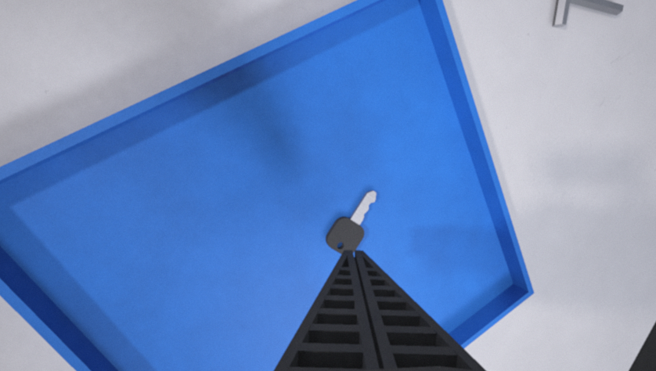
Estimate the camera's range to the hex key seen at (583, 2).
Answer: 19.8 centimeters.
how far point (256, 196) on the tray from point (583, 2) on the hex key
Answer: 22.9 centimeters.
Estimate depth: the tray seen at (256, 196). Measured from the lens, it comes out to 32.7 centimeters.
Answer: 32.7 centimeters.
